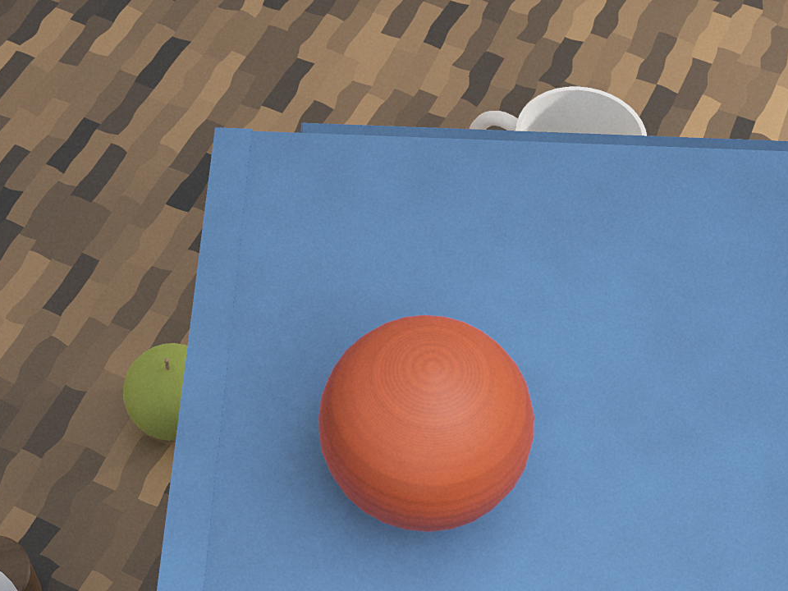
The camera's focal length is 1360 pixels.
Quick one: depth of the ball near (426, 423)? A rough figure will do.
33 centimeters

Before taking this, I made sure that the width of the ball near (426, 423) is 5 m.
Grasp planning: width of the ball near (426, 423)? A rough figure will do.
Roughly 5 centimeters. The 5 m figure must have the wrong number or unit.

